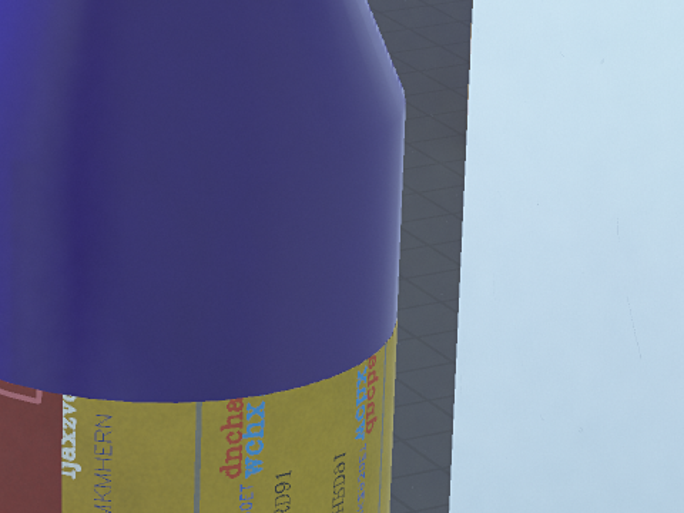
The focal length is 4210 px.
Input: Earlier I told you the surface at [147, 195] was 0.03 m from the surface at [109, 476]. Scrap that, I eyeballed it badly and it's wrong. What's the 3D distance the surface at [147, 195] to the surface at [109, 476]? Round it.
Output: 0.05 m
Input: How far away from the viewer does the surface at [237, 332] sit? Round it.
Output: 0.62 m
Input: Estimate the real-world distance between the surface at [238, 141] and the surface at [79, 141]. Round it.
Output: 0.02 m
